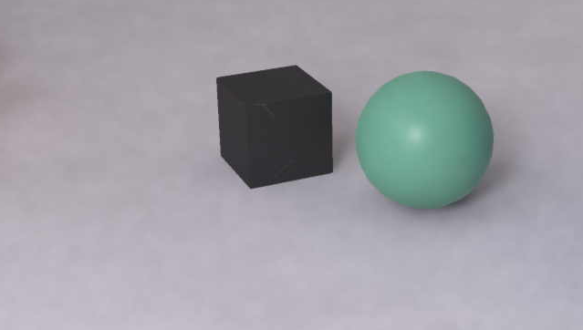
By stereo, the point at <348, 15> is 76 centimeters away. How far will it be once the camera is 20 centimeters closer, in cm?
Going by the figure you gave, it's 56 centimeters.
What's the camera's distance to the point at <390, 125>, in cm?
45 centimeters from the camera.
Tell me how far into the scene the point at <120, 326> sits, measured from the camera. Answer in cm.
The depth is 40 centimeters.
